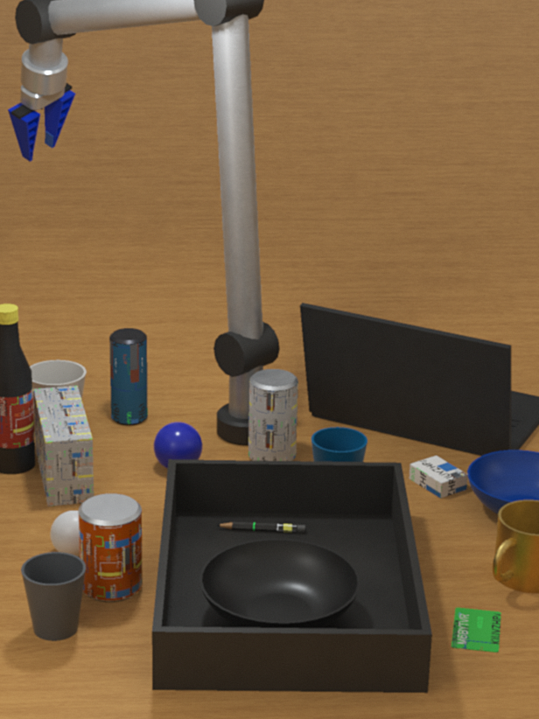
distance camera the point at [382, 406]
around 7.8 feet

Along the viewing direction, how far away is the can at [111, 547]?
around 6.3 feet

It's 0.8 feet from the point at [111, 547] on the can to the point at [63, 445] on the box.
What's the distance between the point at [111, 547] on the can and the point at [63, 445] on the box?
0.8 feet

